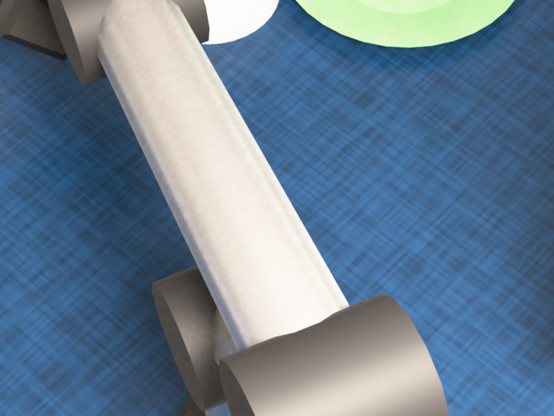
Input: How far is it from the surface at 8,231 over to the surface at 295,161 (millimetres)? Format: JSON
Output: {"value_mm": 222}
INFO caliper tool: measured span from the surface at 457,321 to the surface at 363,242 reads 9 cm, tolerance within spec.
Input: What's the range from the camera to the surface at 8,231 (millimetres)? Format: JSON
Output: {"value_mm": 1054}
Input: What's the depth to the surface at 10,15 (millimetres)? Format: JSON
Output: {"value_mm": 1010}
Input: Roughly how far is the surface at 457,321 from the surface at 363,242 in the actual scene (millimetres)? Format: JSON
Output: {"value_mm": 90}
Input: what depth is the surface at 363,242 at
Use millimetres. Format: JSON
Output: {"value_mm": 1043}
